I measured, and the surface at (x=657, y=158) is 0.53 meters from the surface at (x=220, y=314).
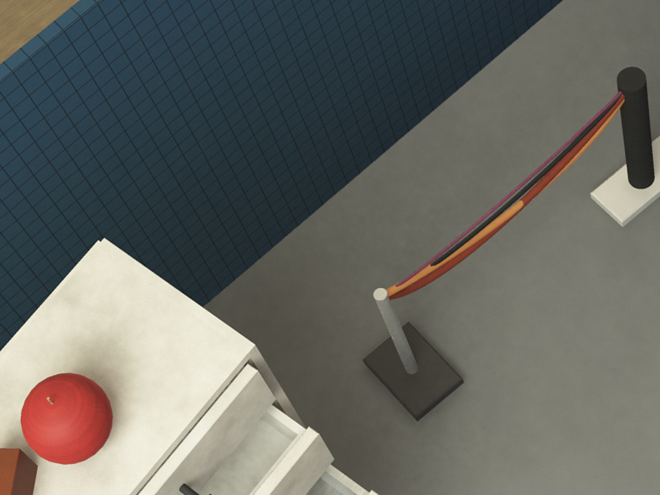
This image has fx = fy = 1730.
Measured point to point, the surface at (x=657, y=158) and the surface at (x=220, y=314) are 0.53 meters apart.
